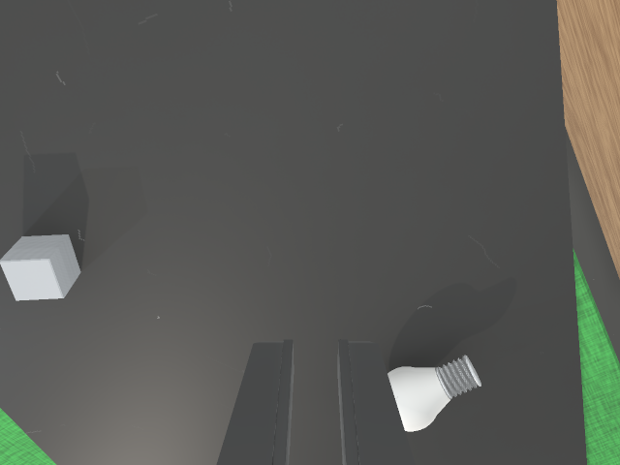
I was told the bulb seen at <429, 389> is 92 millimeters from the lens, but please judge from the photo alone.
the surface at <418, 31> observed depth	175 millimeters
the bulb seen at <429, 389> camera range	236 millimeters
